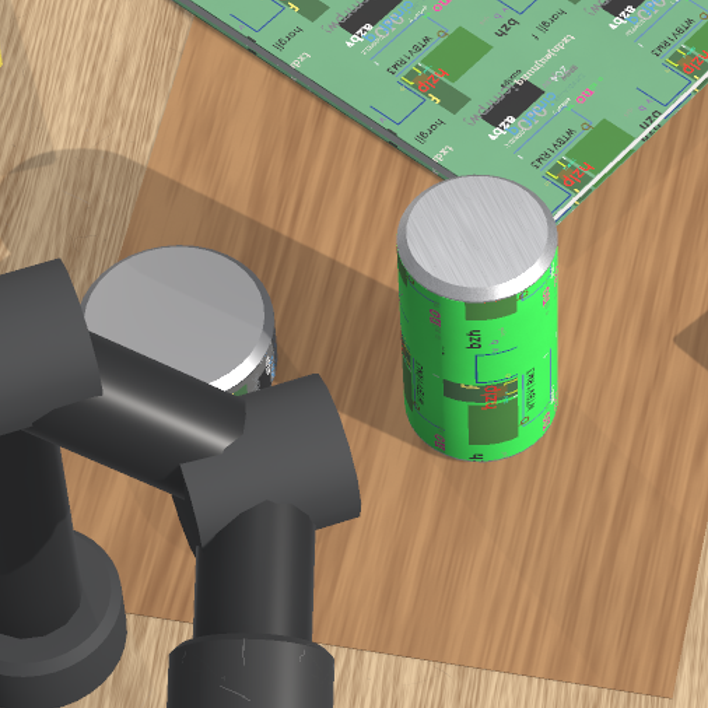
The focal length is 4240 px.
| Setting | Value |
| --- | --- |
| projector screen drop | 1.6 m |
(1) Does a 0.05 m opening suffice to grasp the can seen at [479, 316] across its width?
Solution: No.
